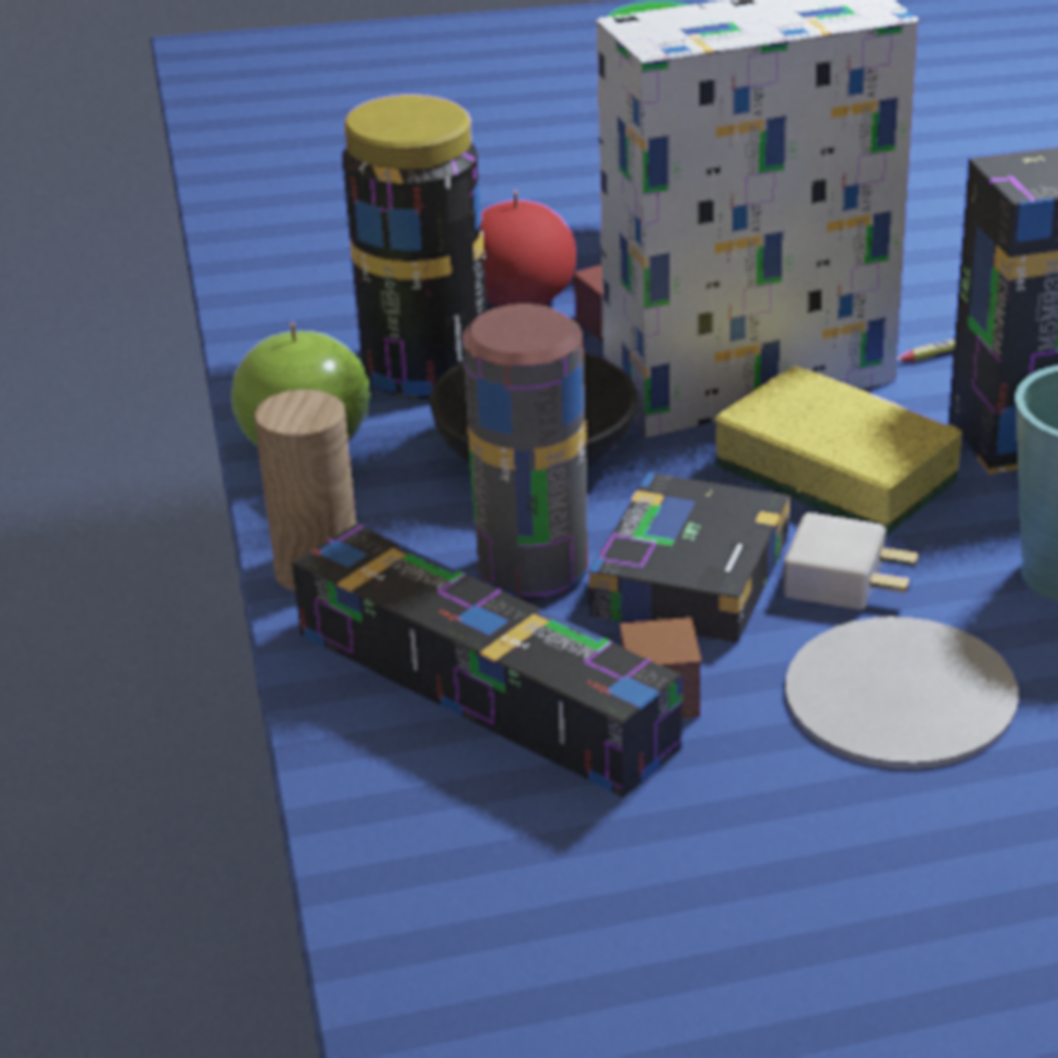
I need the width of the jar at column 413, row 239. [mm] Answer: It's about 67mm across.
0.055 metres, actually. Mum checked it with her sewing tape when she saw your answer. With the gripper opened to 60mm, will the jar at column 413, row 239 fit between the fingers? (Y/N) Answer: Y.
